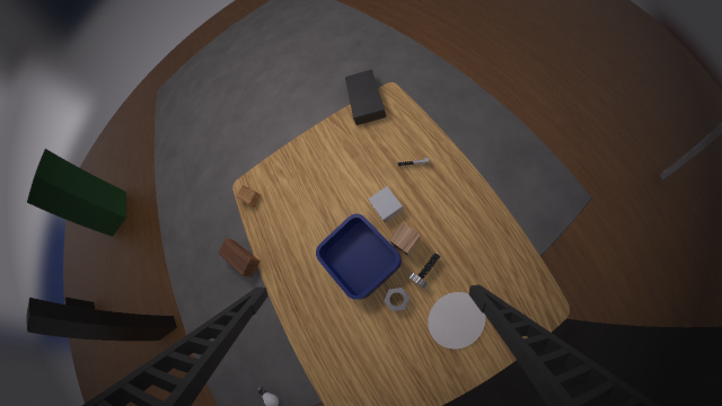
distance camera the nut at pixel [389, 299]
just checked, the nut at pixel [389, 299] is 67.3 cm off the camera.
67.3 cm
